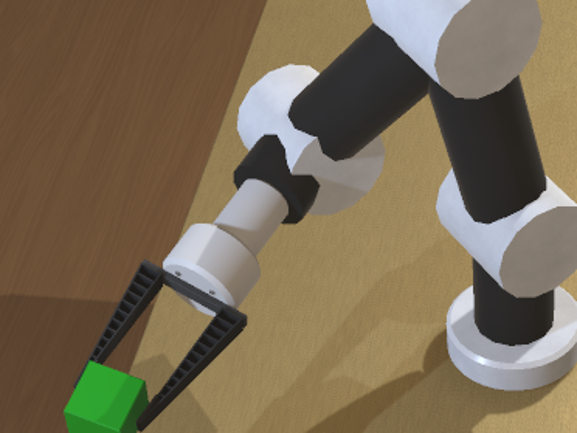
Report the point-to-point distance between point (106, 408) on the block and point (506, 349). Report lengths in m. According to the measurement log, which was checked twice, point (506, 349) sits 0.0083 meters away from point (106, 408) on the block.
I think there's been a mix-up: it looks like 0.39 meters, not 0.0083 meters.
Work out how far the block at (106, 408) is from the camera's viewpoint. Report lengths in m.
1.38 meters from the camera.
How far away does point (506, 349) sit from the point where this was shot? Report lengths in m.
It's roughly 1.56 meters from the lens.
